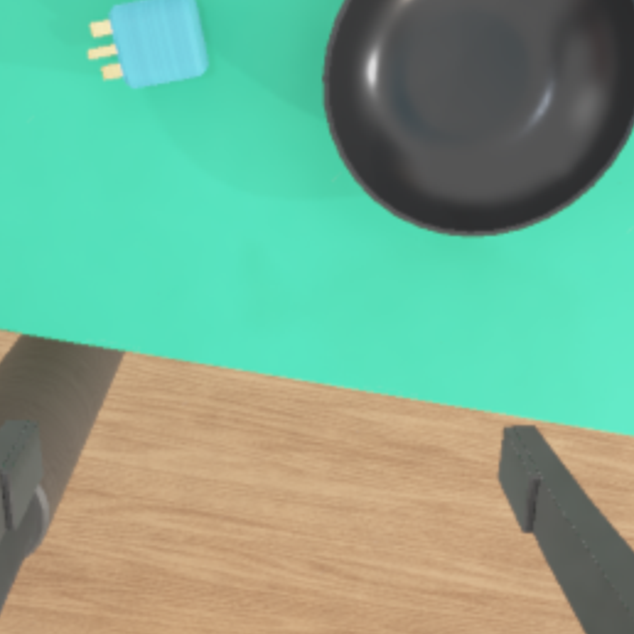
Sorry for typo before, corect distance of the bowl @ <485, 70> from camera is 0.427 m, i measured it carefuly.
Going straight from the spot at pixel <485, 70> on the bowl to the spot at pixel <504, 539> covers 1.154 m.
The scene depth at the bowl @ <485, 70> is 0.427 m.
